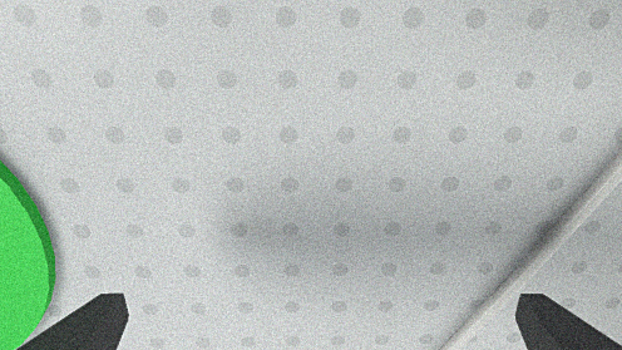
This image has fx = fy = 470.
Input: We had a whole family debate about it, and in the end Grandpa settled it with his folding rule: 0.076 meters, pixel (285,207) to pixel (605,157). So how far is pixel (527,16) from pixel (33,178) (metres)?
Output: roughly 0.113 meters
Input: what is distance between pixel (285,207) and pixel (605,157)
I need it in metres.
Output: 0.076 meters
